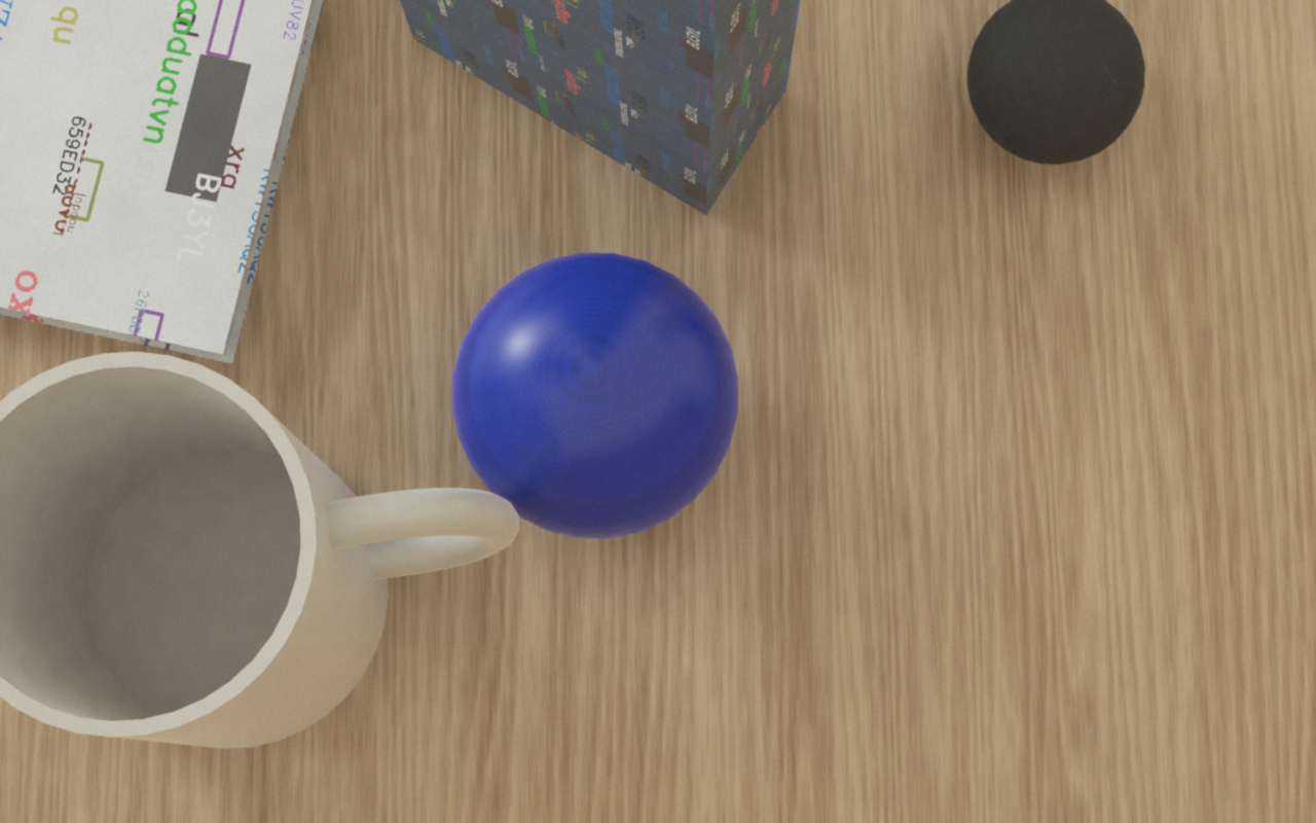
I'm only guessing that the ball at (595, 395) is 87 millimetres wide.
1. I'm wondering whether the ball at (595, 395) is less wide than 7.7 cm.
Yes.
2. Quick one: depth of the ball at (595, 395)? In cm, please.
Approx. 50.2 cm.
